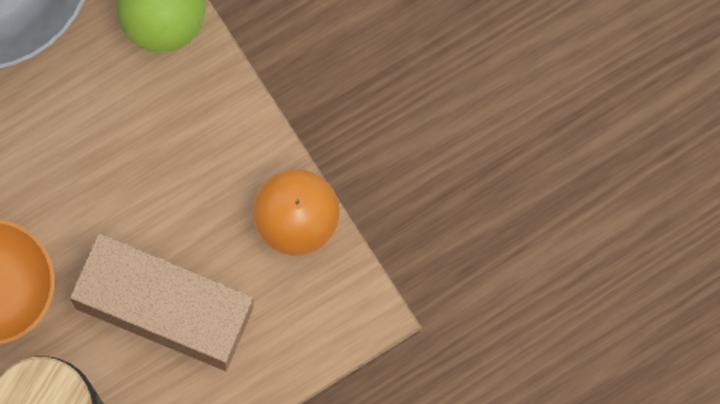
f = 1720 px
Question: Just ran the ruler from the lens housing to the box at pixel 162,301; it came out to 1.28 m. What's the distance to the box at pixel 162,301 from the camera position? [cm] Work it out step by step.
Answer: Distance from the camera = 128.0 cm (given)
So the depth is 128.0 cm.
